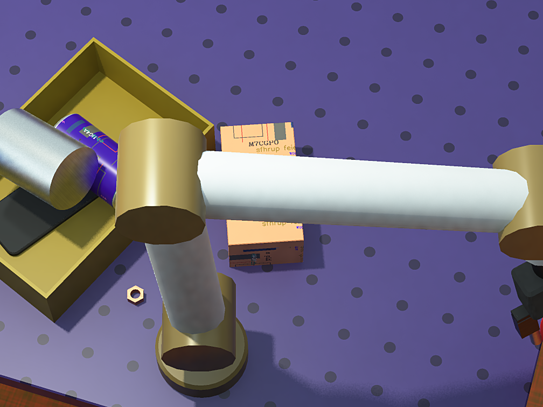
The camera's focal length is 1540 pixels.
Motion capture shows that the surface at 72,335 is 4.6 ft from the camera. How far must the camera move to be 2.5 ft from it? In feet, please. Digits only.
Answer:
2.1
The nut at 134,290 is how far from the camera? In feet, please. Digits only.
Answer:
4.7
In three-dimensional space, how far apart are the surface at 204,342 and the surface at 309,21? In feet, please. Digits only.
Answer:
1.4
